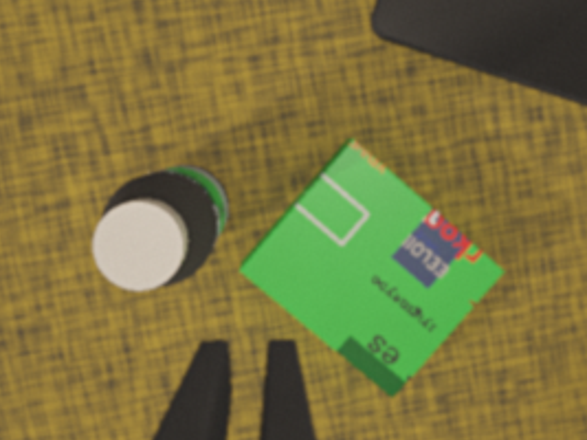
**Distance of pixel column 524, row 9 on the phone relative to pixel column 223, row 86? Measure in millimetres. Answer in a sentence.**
Going straight from pixel column 524, row 9 on the phone to pixel column 223, row 86 covers 165mm.

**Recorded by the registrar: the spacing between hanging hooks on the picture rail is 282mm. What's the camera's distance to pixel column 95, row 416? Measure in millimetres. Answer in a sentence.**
Relative to the camera, pixel column 95, row 416 sits at a depth of 368mm.

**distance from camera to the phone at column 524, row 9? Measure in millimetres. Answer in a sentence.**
The camera is separated from the phone at column 524, row 9 by 343mm.

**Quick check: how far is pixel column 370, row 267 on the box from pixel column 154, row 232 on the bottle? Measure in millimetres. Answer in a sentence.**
From pixel column 370, row 267 on the box to pixel column 154, row 232 on the bottle it is 144mm.

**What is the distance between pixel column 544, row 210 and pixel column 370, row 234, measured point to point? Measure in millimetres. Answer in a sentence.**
The vector from pixel column 544, row 210 to pixel column 370, row 234 has a length of 105mm.

